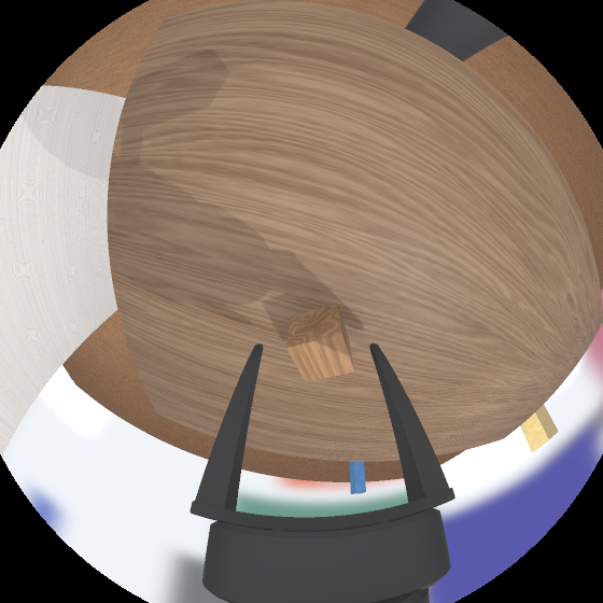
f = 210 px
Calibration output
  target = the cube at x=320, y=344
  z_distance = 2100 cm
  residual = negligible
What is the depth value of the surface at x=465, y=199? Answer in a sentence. It's about 10.1 cm away.
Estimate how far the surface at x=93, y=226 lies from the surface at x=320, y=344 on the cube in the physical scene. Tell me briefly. Just about 55 cm.
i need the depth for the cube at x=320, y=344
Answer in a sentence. About 12.2 cm, going by the photo. Is 2100 cm a typo?
